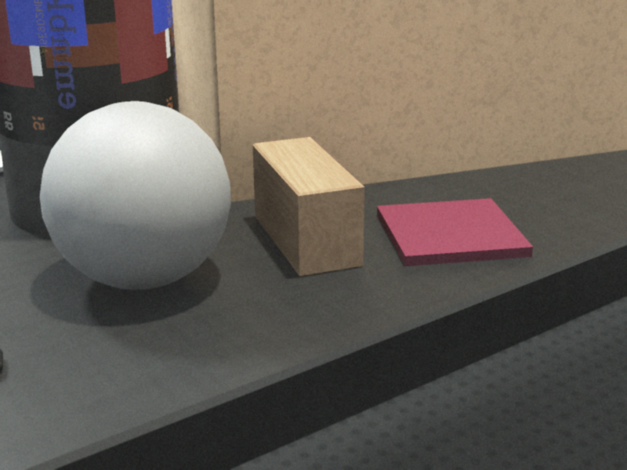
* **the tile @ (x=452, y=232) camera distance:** 0.38 metres
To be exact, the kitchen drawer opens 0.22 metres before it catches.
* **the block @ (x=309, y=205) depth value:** 0.34 metres
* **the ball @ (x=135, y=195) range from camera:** 0.31 metres
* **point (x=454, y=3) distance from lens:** 0.42 metres
